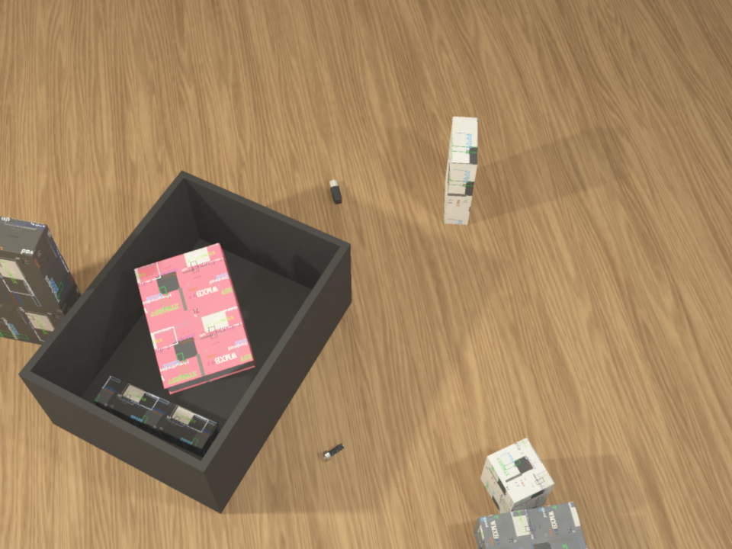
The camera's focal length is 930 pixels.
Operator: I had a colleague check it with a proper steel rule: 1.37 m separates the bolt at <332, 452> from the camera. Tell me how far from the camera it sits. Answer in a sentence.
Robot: The depth is 1.37 m.
